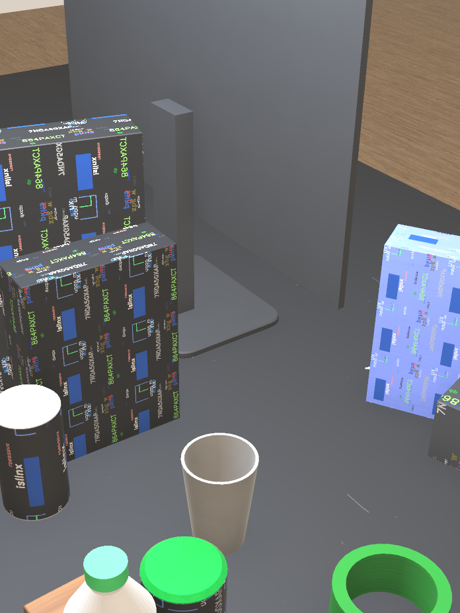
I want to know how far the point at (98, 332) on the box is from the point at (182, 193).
about 27.4 centimeters
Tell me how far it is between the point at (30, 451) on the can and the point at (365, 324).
about 52.5 centimeters
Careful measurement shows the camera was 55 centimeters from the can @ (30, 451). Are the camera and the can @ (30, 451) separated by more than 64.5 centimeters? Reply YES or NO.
NO
